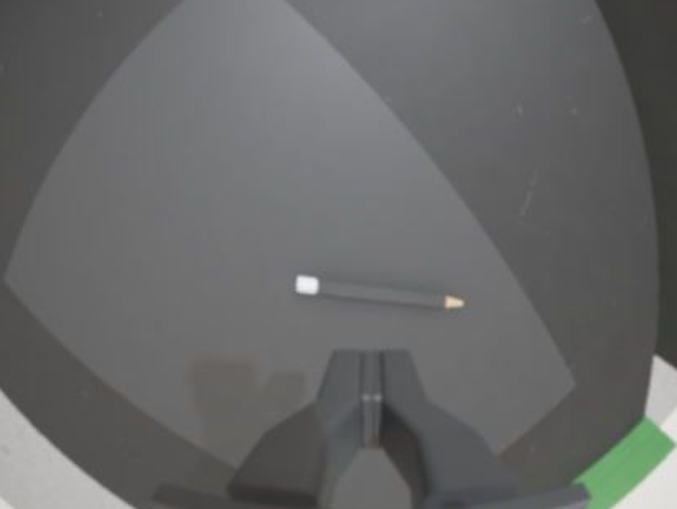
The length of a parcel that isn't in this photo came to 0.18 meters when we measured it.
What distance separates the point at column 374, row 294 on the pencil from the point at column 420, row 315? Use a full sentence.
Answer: The point at column 374, row 294 on the pencil and the point at column 420, row 315 are 0.052 meters apart.
